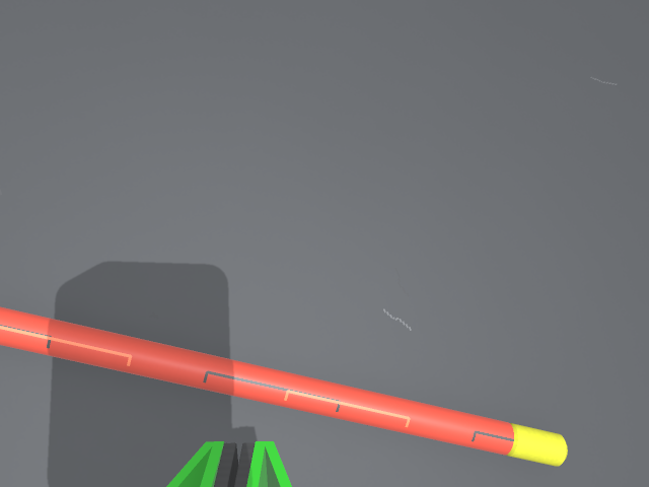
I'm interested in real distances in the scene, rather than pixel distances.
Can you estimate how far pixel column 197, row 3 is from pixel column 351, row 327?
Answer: 96 mm or so.
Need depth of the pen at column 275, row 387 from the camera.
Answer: About 120 mm.
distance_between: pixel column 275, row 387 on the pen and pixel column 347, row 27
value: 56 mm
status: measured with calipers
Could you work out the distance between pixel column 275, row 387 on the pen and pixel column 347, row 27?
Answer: 56 mm
